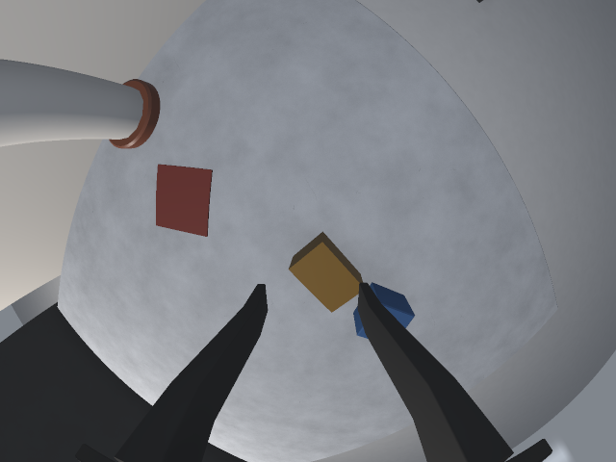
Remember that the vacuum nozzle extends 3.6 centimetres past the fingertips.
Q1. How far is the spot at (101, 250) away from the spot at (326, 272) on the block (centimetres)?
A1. approximately 35.4 centimetres

